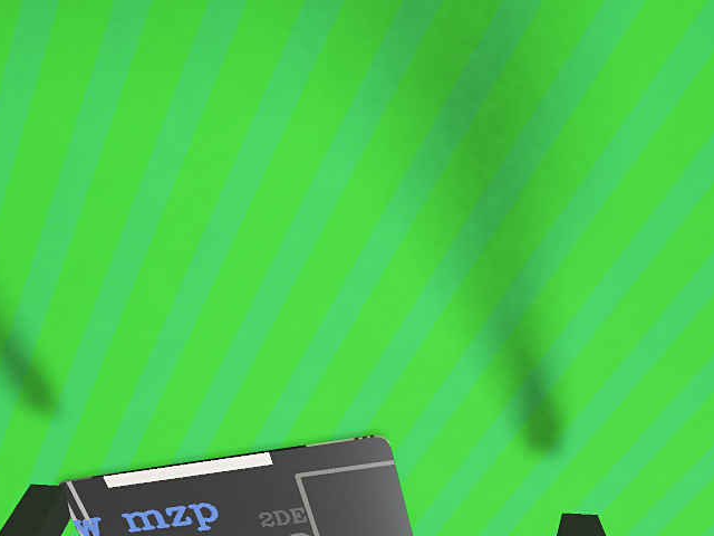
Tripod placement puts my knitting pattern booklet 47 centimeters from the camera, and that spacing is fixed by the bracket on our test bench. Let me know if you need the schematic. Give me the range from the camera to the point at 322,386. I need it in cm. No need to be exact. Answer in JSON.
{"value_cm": 14}
